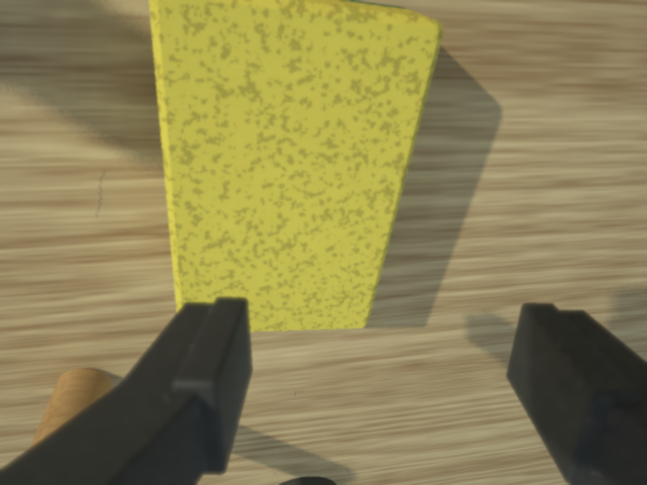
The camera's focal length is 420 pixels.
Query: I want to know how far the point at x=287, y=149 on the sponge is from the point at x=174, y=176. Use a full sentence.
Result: A straight line from the point at x=287, y=149 on the sponge to the point at x=174, y=176 would be 3.1 cm long.
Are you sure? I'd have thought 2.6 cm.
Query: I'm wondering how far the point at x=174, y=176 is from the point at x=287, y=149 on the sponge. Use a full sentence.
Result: Taking depth into account, the point at x=287, y=149 on the sponge and the point at x=174, y=176 are 3.1 cm apart.
